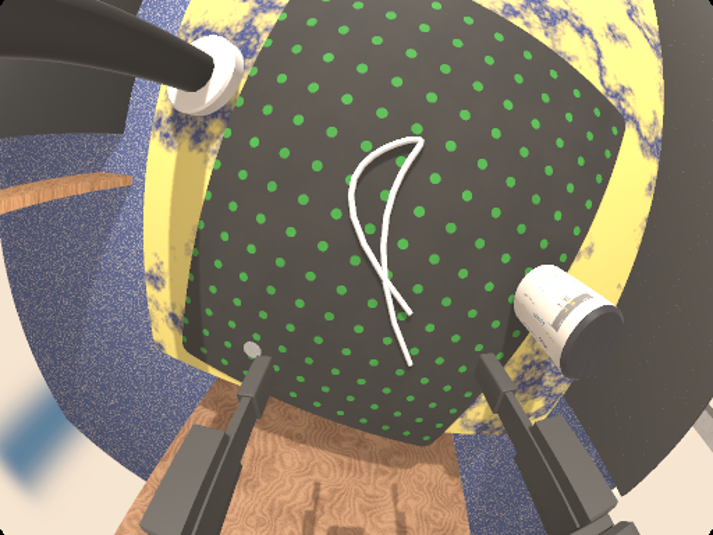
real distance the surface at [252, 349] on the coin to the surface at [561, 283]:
35 centimetres.
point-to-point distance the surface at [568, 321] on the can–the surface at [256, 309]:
31 centimetres.
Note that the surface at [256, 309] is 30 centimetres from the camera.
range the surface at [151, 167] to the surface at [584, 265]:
54 centimetres.
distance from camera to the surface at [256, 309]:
30 centimetres.
